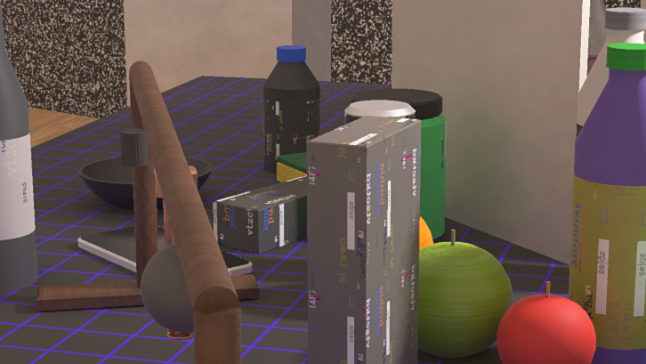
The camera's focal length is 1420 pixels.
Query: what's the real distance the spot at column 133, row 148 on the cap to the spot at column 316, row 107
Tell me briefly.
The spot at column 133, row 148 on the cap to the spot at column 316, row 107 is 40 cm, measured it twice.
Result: 40 cm
